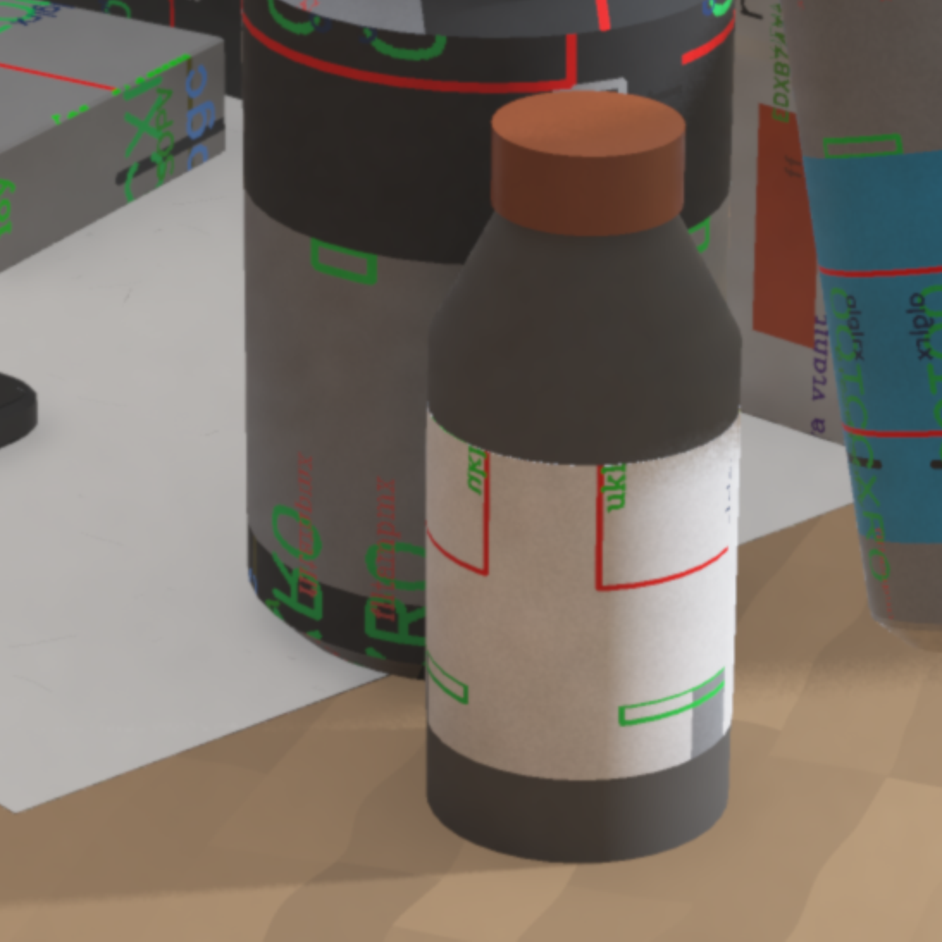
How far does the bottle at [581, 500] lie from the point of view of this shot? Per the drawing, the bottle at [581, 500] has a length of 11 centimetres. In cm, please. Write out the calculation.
Real size ≈ 11.0 cm (from the question)
Edges: (580, 863), (586, 92)
Size in the image = √((586 − 580)² + (863 − 92)²) = 771 px
Focal length ≈ 5080 px
Distance = focal length × real size ÷ size in the image = 5080 × 11.0 ÷ 771 = 72.5 cm
